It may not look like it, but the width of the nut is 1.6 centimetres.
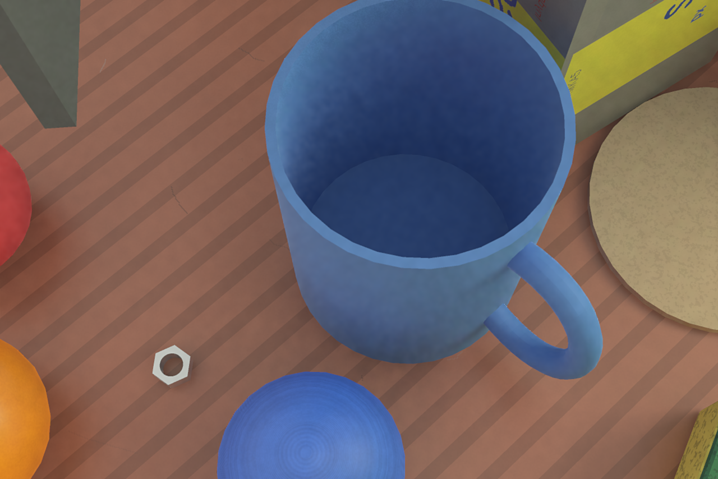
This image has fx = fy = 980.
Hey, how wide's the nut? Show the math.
Physical size: about 1.6 cm (your figure)
Answer: 1.6 cm
